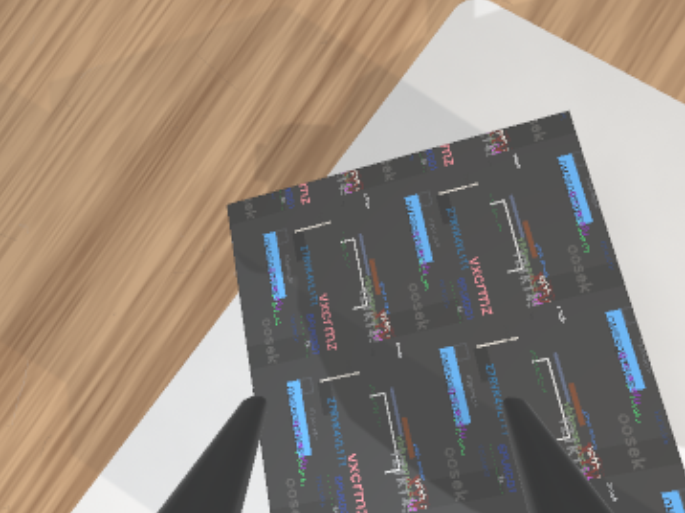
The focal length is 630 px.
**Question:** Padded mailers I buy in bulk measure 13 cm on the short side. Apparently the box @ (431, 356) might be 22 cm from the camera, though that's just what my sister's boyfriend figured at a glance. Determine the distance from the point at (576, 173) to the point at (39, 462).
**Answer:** 34.4 cm

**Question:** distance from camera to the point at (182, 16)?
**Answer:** 42.6 cm

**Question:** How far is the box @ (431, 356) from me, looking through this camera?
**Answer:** 24.8 cm

